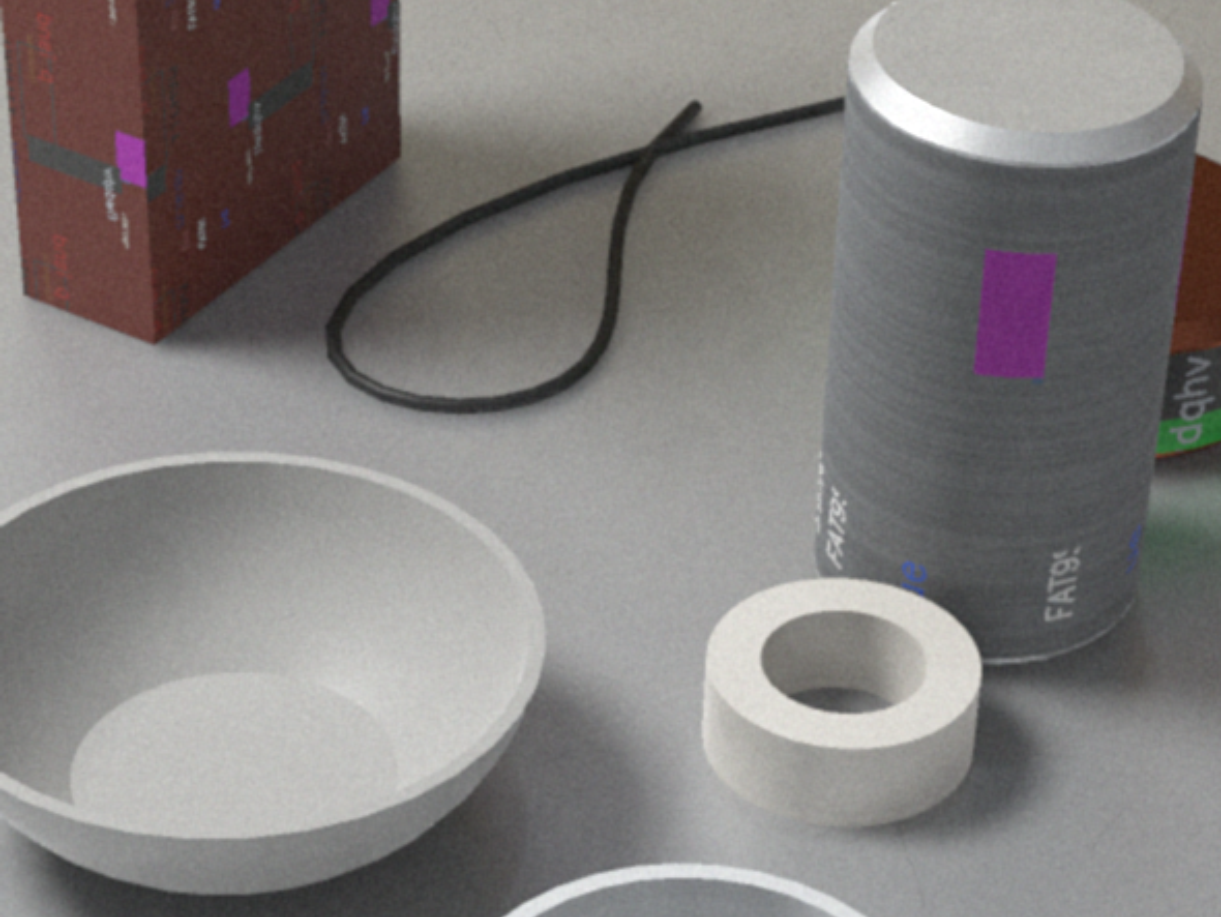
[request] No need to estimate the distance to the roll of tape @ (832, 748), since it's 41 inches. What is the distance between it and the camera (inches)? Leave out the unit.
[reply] 41
